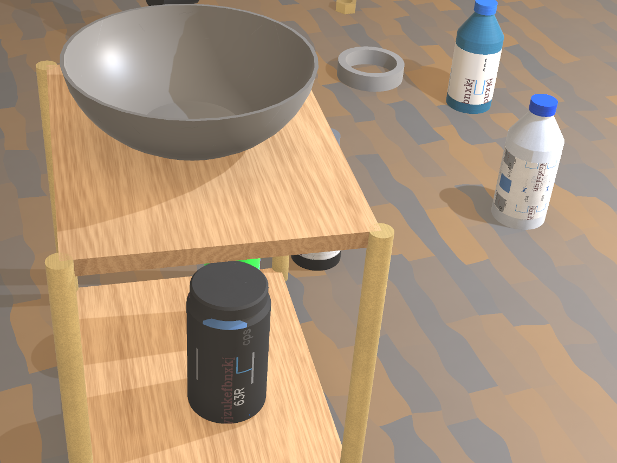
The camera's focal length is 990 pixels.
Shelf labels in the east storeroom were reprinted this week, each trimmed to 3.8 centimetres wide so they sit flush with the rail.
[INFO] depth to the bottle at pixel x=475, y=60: 134.1 centimetres
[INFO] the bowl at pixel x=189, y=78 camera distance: 83 centimetres
